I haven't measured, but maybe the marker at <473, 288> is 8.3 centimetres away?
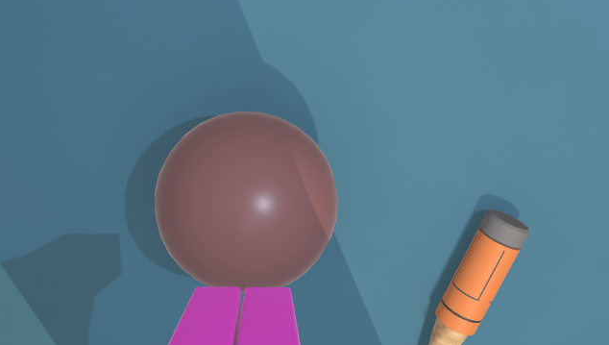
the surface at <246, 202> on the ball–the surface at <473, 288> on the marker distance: 11.3 centimetres.
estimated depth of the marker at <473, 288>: 27.4 centimetres.
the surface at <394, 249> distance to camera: 28.7 centimetres.
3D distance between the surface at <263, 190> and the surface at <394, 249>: 9.4 centimetres.
